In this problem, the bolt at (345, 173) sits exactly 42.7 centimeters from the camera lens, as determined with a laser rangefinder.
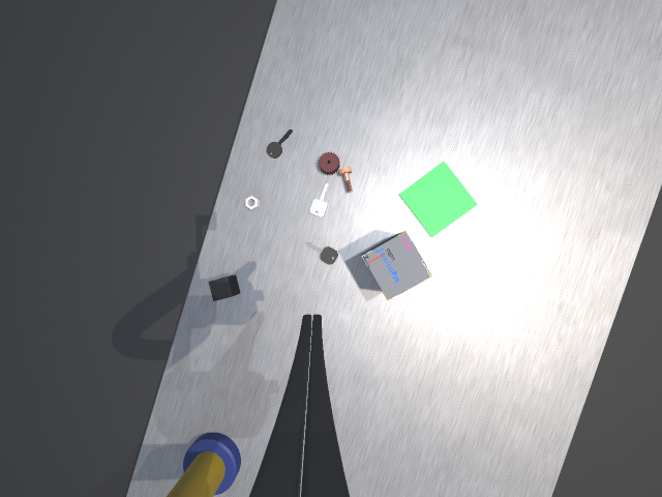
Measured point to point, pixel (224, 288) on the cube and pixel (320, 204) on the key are 19.9 centimeters apart.
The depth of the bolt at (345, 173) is 42.7 centimeters.
